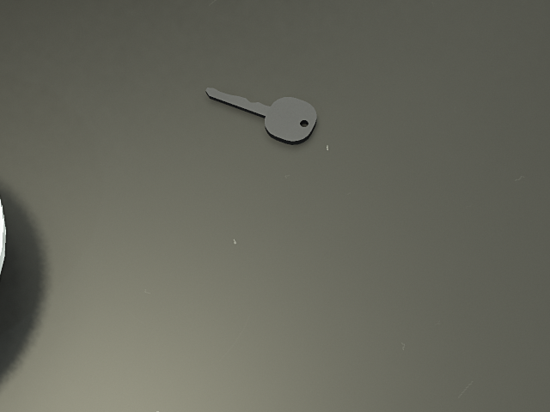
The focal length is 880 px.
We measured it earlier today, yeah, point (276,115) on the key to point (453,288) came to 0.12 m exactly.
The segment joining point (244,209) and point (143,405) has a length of 0.1 m.
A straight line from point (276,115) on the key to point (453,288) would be 0.12 m long.
